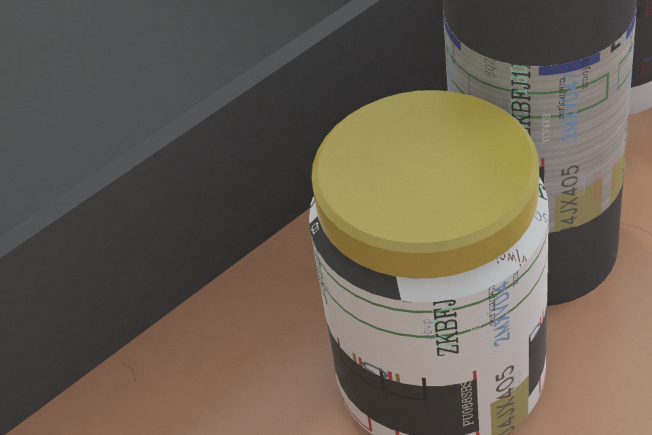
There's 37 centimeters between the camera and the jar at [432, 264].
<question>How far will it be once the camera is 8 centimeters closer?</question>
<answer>29 centimeters</answer>
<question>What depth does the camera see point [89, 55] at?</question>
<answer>60 centimeters</answer>
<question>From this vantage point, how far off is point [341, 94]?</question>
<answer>50.3 centimeters</answer>
